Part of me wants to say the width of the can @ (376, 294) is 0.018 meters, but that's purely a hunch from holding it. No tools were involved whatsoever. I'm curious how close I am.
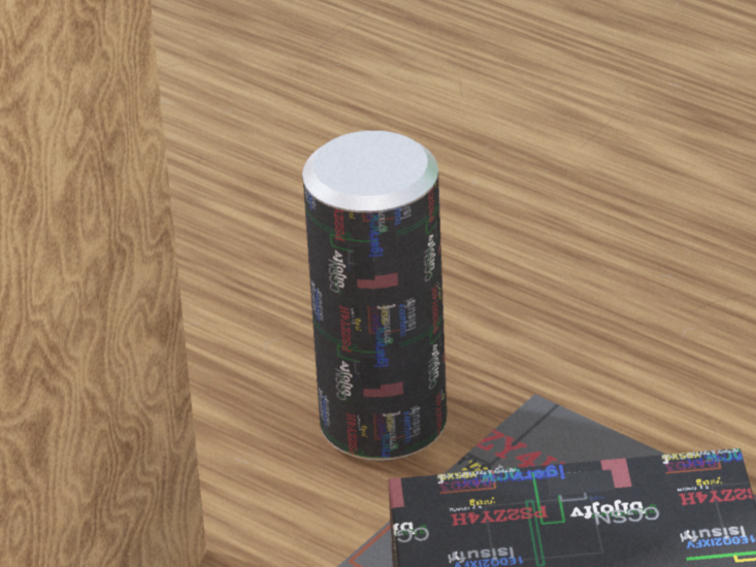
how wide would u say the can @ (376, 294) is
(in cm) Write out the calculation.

Distance ~ 114.3 cm
Edge pixels: (312, 300), (441, 291)
Span in pixels = sqrt((441 - 312)**2 + (300 - 291)**2) = 129 px
Focal length ~ 2870 px
Physical span = distance * span in pixels / focal length = 114.3 * 129 / 2870 = 5.1 cm
